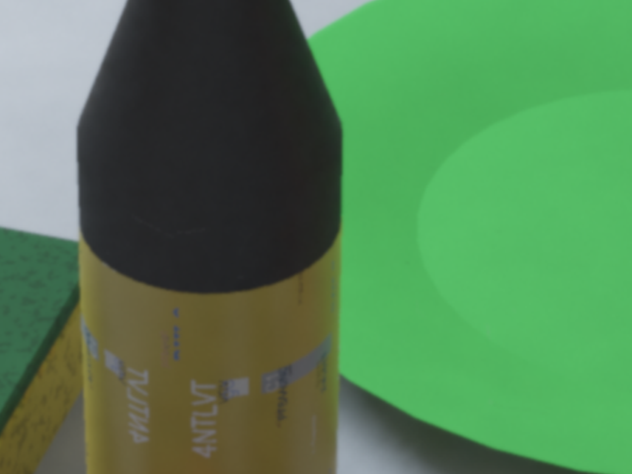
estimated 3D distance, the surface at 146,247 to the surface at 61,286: 5.6 inches
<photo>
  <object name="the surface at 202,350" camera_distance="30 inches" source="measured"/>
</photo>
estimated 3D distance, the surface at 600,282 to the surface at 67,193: 6.1 inches
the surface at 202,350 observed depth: 30 inches
